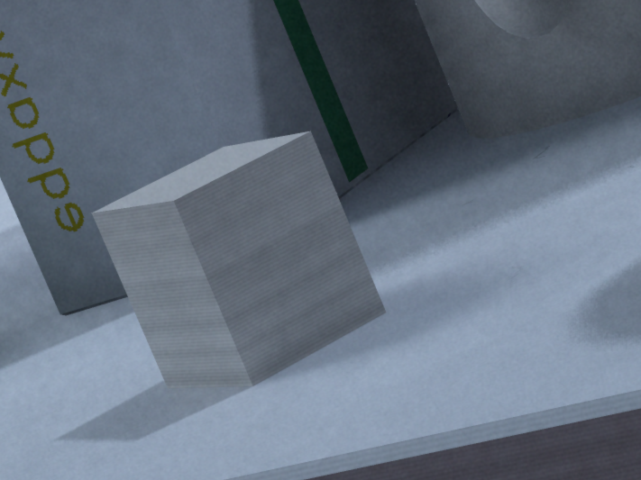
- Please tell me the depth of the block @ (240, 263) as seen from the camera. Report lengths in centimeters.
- About 48.3 centimeters
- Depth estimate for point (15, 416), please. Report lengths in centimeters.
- About 54.3 centimeters
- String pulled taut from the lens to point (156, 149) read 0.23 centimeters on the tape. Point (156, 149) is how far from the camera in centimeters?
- That 0.23 centimeters doesn't fit this picture. I'd estimate 60.6 centimeters.
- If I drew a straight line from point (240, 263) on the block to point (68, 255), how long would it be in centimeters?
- About 15 centimeters
